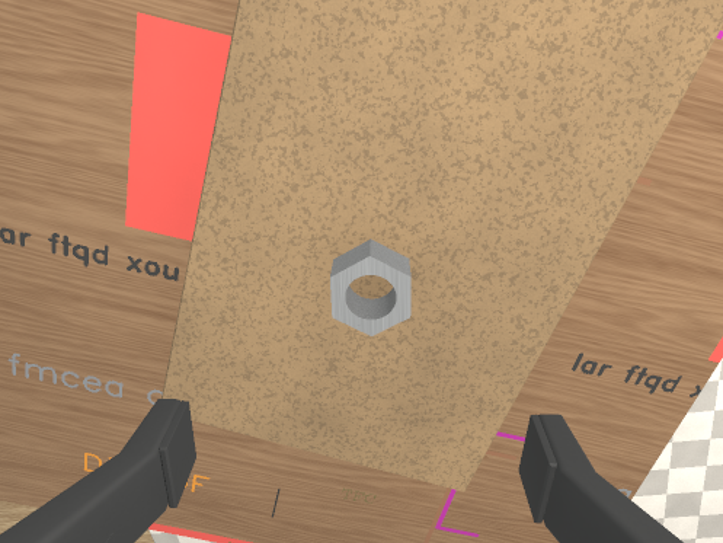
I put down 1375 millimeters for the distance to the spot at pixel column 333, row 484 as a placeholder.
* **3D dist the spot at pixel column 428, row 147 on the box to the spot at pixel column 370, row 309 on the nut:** 71 millimeters
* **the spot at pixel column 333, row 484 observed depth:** 339 millimeters
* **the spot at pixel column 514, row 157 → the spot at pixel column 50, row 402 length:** 297 millimeters
